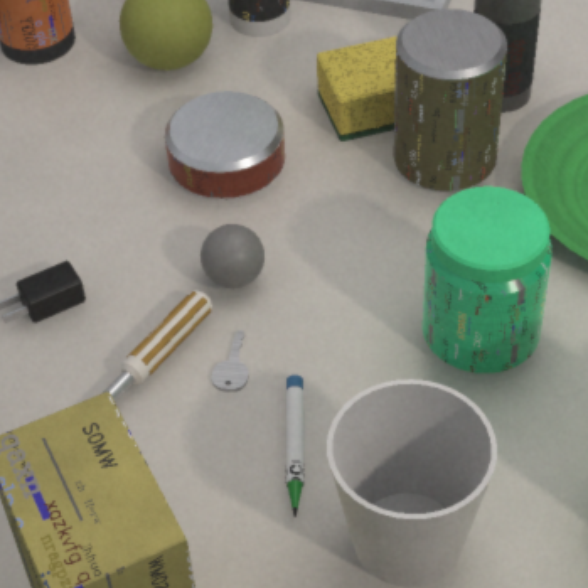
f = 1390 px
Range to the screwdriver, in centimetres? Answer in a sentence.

Along the camera's viewing axis, the screwdriver is 87.7 centimetres out.

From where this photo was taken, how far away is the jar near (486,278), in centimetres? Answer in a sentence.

Relative to the camera, the jar near (486,278) sits at a depth of 80.7 centimetres.

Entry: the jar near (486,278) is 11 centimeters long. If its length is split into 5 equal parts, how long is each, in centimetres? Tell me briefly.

That comes to 2.2 centimetres.

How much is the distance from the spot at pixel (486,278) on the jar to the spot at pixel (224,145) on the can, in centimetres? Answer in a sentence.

The distance from the spot at pixel (486,278) on the jar to the spot at pixel (224,145) on the can is 24.1 centimetres.

